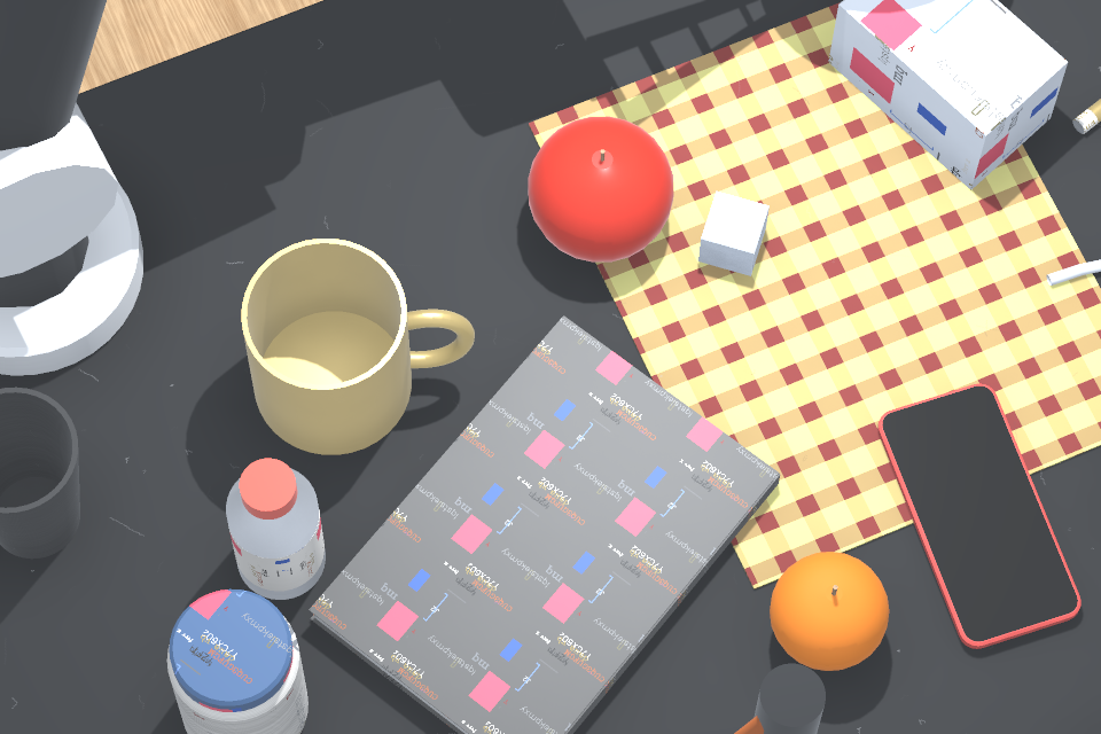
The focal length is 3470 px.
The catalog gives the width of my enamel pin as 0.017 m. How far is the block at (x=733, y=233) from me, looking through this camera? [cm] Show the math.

Actual size ~ 3.3 cm
Edges: (706, 225), (761, 241)
Size in the image = sqrt((761 - 706)**2 + (241 - 225)**2) = 57 px
Depth = focal length * actual size / size in the image = 3470 * 3.3 / 57 = 200.9 cm
